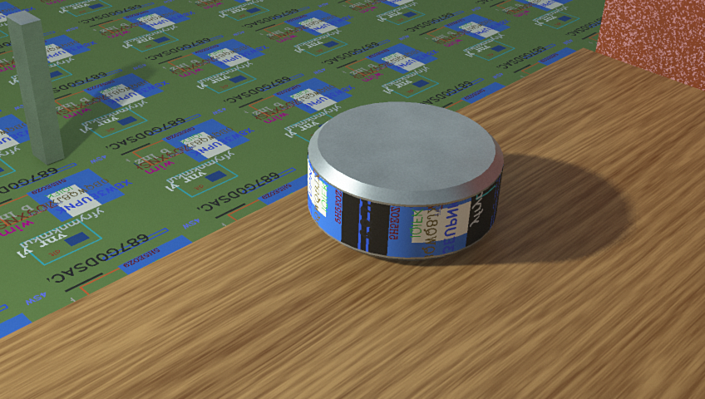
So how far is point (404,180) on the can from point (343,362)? 0.08 m.
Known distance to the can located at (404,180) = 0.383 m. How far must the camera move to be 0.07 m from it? 0.313 m.
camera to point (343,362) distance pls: 0.343 m.
